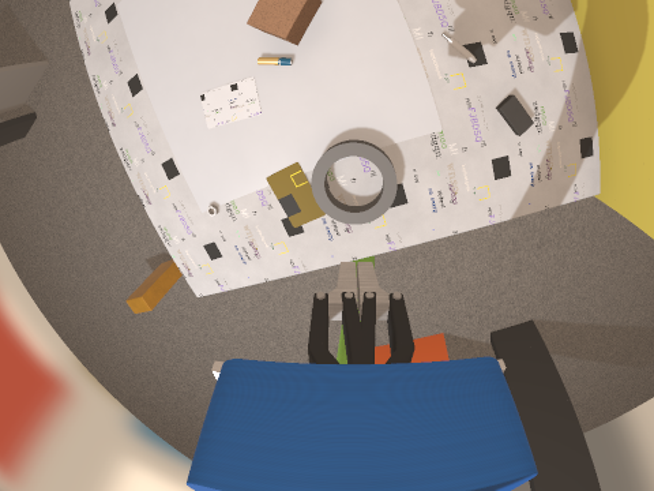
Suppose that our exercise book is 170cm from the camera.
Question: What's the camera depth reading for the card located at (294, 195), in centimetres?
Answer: Depth: 41.4cm.

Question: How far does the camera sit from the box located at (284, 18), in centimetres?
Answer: Its depth is about 25.2cm.

